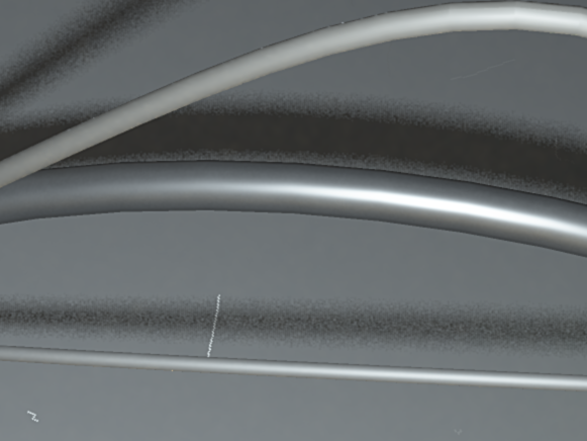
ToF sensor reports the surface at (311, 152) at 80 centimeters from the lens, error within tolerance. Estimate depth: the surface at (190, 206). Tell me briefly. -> Measured from the camera, the surface at (190, 206) is 60.9 centimeters away.
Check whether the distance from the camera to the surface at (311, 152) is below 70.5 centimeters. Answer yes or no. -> No
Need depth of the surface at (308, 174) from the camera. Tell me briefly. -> Relative to the camera, the surface at (308, 174) sits at a depth of 60.1 centimeters.
